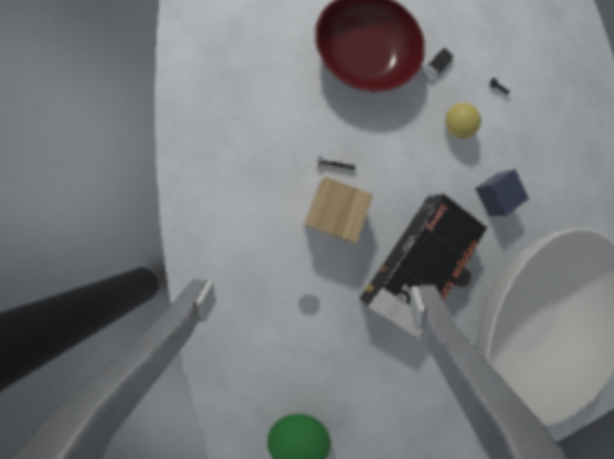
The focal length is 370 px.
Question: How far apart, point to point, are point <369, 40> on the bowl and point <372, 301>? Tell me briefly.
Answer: 24.2 centimetres

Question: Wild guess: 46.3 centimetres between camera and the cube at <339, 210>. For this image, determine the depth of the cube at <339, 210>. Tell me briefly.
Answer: 28.9 centimetres from the camera.

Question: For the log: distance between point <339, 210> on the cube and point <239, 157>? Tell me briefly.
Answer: Looks like 10.3 centimetres.

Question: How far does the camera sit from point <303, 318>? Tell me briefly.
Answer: The depth is 33.1 centimetres.

